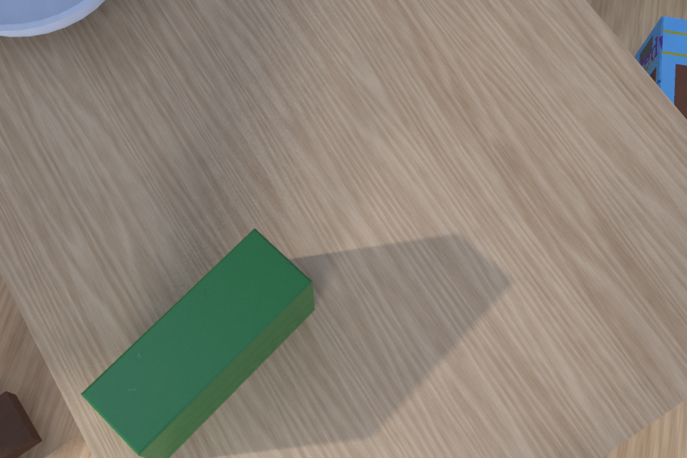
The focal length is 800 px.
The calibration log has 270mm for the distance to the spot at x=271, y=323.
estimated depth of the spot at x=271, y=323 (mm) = 270
